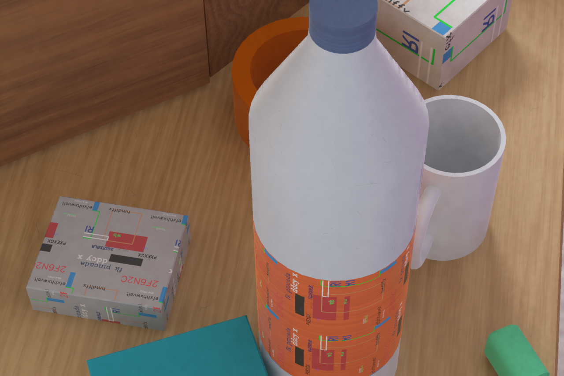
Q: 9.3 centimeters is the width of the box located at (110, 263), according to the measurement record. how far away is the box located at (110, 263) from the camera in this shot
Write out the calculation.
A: Physical size = 9.3 cm, as given
Edges: (39, 251), (181, 274)
Apparent size = sqrt((181 - 39)**2 + (274 - 251)**2) = 144 px
Focal length ~ 1250 px
Distance from the camera = focal length * physical size / apparent size = 1250 * 9.3 / 144 = 80.7 cm
